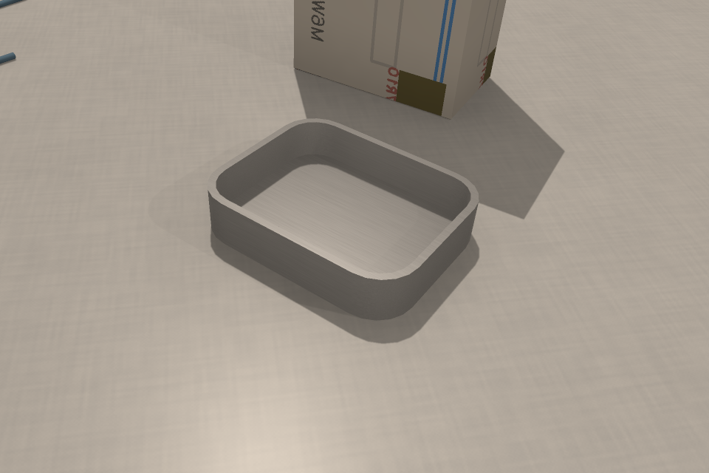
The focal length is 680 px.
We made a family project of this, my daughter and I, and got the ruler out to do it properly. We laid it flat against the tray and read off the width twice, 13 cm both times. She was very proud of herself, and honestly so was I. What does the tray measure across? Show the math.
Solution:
Physical size = 13.0 cm (your figure)
No estimate is needed, so the answer is 13.0 cm.
